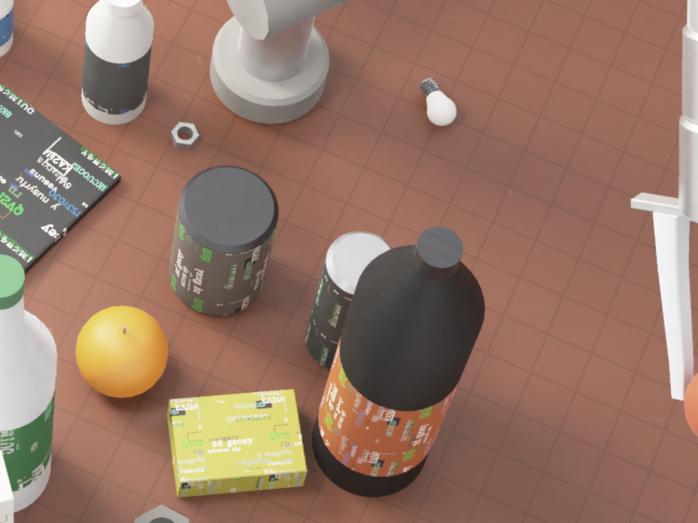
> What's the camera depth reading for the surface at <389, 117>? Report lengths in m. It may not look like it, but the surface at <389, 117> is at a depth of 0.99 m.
0.99
